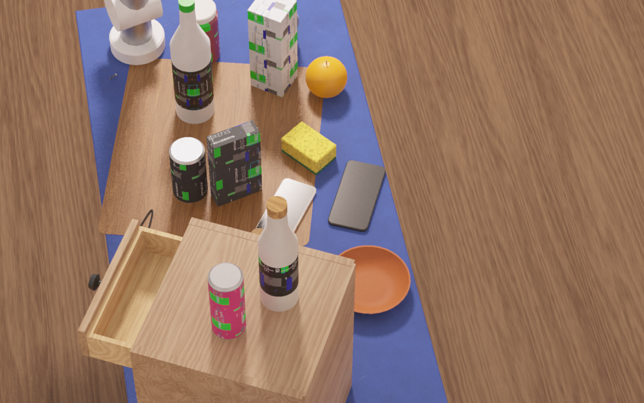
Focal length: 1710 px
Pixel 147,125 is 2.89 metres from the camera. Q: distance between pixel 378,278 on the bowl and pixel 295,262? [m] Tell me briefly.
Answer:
It comes to 0.49 metres.
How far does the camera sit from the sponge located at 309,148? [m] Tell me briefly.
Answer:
The depth is 2.82 metres.
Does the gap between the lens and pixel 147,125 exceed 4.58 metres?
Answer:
No
